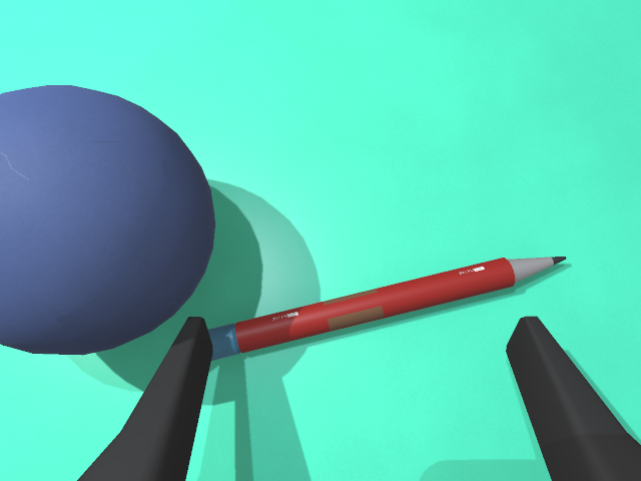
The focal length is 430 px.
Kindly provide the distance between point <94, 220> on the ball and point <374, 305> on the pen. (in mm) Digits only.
77
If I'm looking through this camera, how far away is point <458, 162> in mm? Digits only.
149
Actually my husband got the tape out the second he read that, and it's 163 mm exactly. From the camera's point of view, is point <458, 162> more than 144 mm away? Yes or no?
Yes
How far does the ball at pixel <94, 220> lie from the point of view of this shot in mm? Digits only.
91
